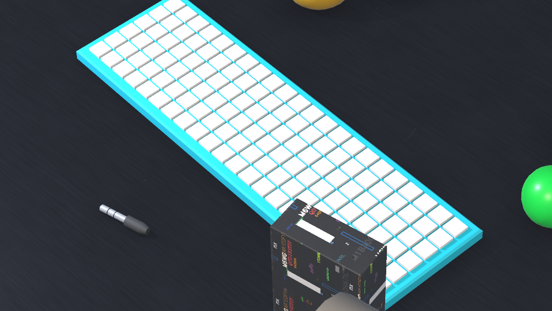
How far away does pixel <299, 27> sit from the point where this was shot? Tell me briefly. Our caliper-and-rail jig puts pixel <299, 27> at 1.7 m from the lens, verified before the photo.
Depth: 1.7 m.

